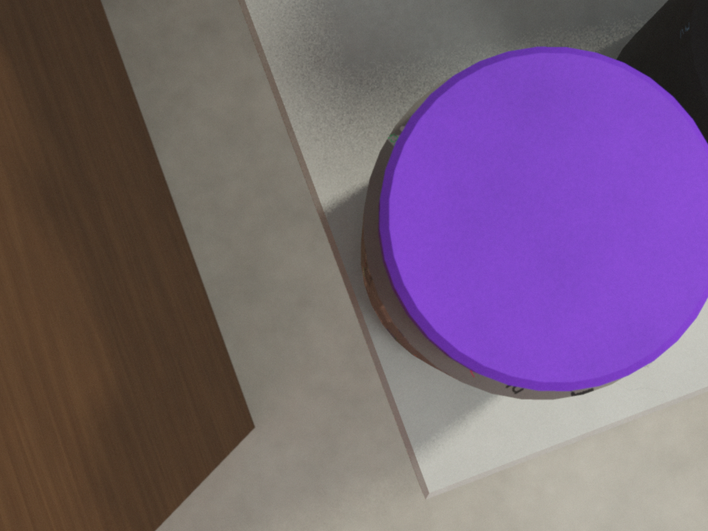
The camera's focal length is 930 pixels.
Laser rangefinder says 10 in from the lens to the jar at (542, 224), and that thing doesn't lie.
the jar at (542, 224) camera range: 10 in
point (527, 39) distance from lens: 16 in
